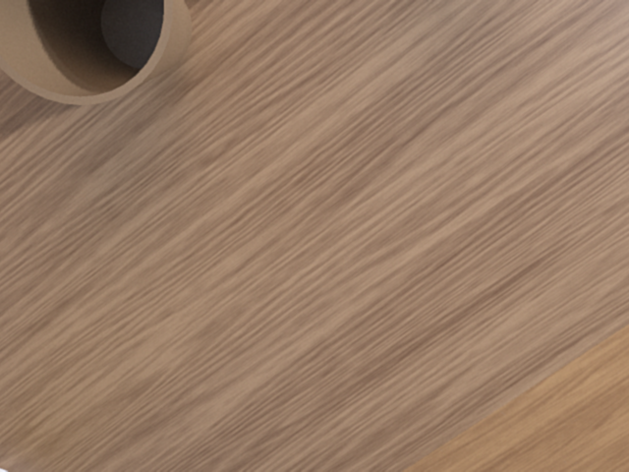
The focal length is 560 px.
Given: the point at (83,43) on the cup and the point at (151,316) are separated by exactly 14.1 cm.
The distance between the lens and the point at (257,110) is 27.5 cm.
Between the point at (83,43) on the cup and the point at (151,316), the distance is 14.1 cm.
